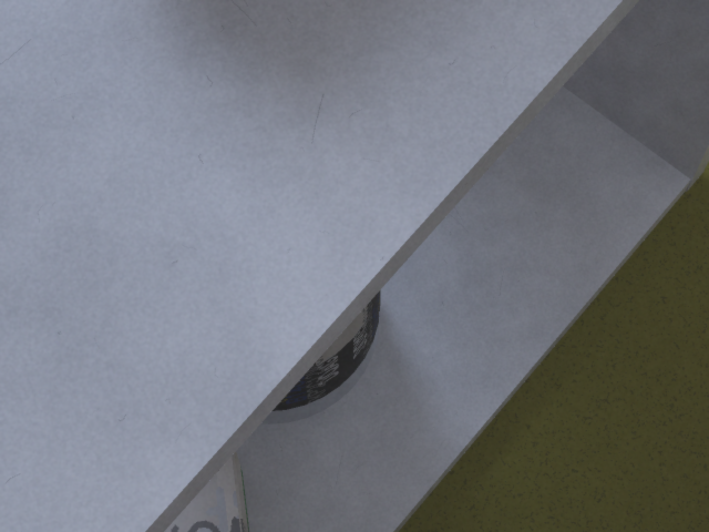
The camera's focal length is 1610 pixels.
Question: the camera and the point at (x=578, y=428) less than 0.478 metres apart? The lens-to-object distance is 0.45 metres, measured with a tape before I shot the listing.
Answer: Yes.

